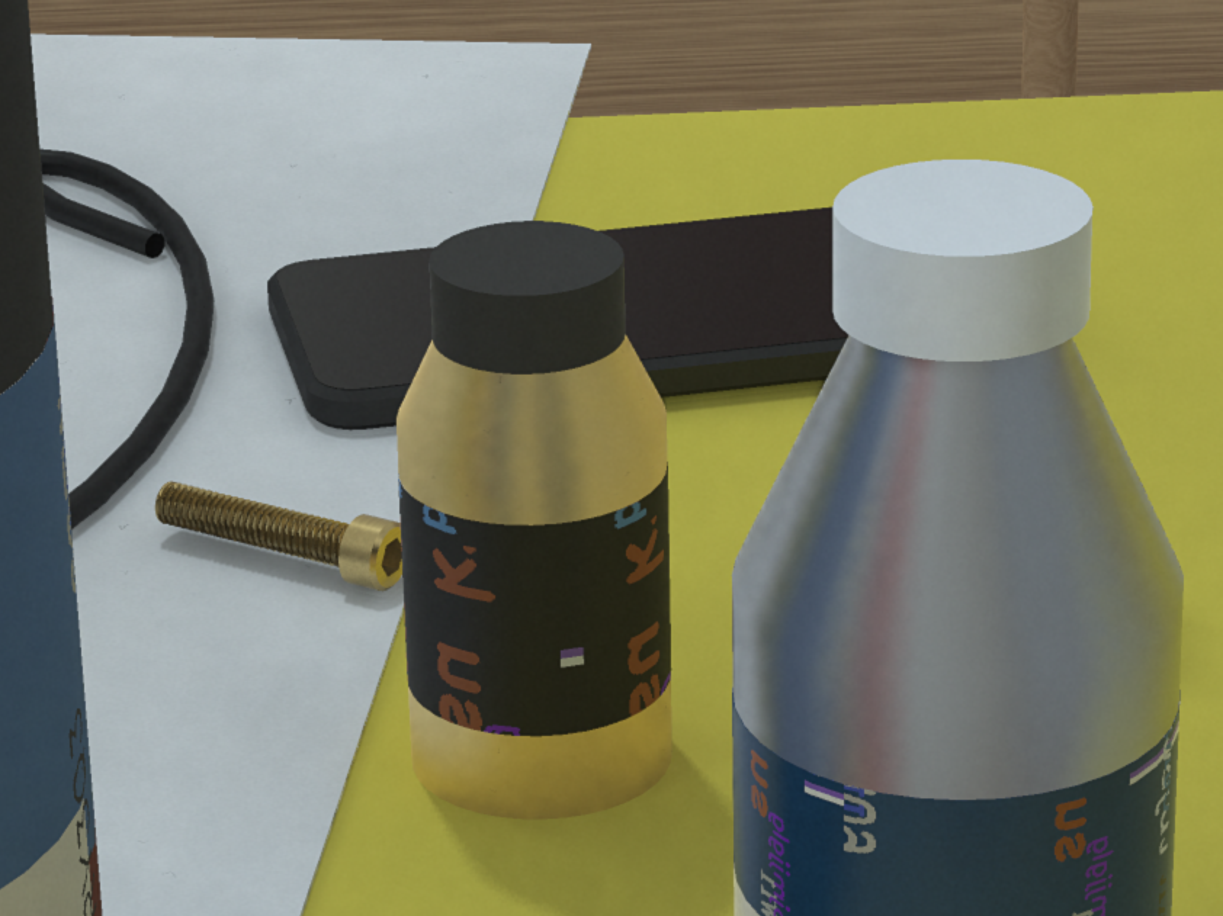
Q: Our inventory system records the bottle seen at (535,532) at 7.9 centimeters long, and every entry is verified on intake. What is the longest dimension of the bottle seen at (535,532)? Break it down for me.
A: Actual size ≈ 7.9 cm (given)
So the length is 7.9 cm.
